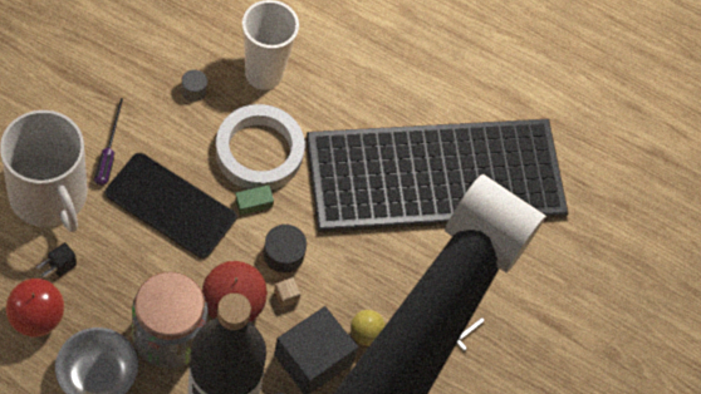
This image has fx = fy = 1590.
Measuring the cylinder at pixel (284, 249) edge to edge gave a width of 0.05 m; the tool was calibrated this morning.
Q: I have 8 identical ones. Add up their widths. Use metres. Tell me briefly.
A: That comes to 0.4 m.
